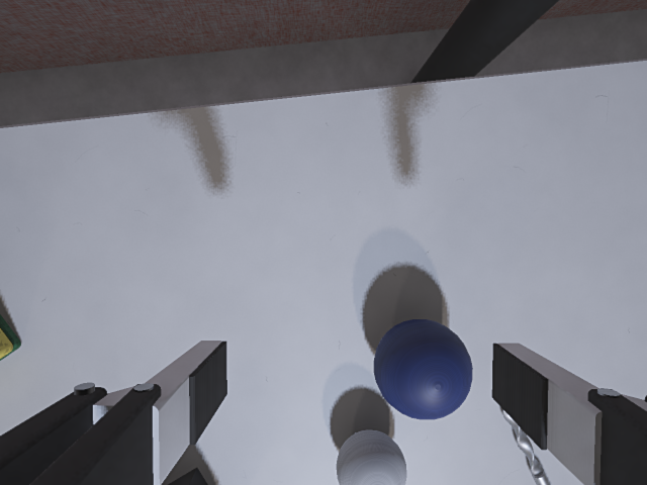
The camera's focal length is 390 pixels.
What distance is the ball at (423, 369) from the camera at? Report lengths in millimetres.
roughly 206 millimeters

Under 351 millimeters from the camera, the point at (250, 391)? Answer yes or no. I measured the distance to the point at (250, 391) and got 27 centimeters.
yes

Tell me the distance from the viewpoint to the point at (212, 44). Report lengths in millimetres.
roughly 897 millimeters

